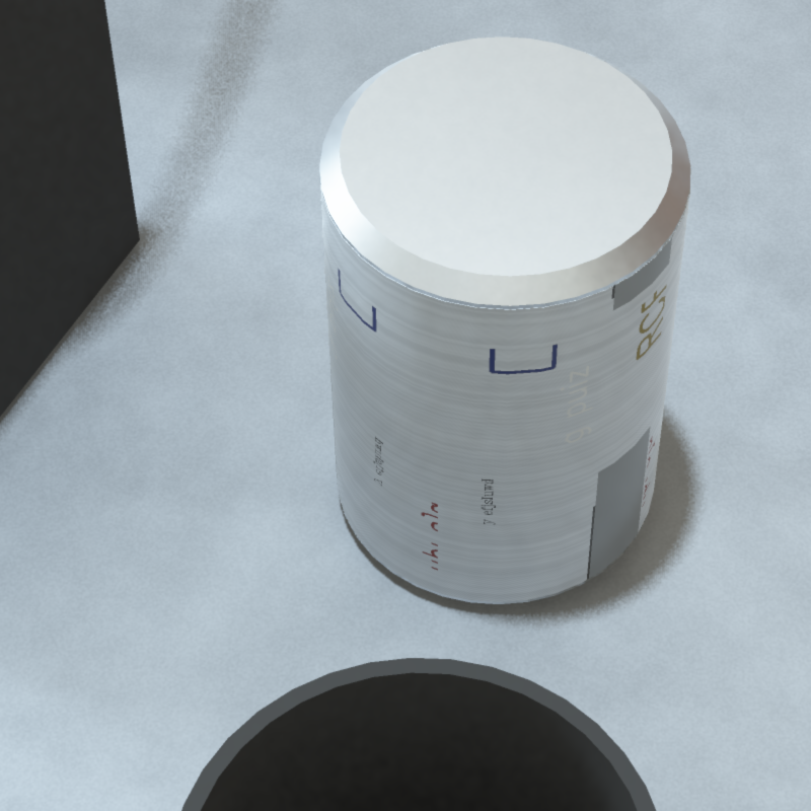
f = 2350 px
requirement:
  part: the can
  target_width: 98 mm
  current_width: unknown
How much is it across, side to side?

71 mm

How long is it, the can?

126 mm

